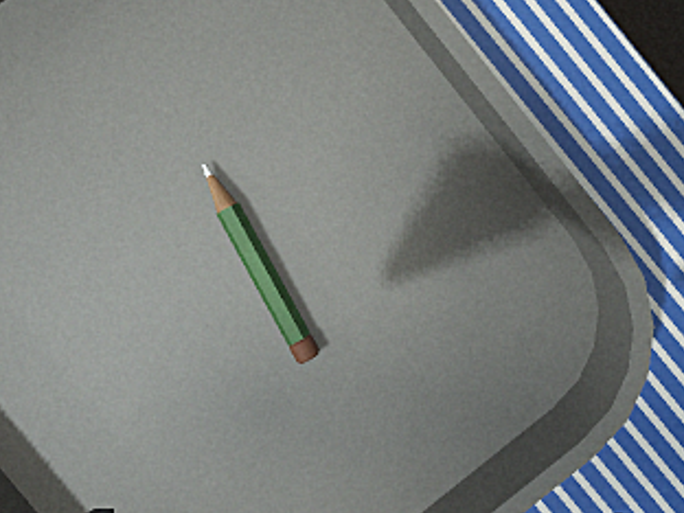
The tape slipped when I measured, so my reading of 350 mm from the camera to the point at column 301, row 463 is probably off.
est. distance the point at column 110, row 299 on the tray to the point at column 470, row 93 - 171 mm
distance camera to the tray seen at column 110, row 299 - 274 mm
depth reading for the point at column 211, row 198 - 267 mm
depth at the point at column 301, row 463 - 278 mm
